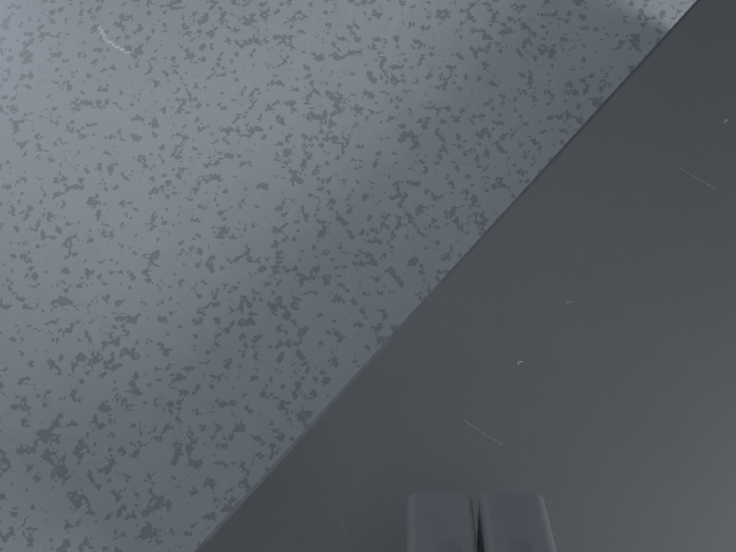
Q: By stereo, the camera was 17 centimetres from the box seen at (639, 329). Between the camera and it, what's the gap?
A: Depth: 17 centimetres.
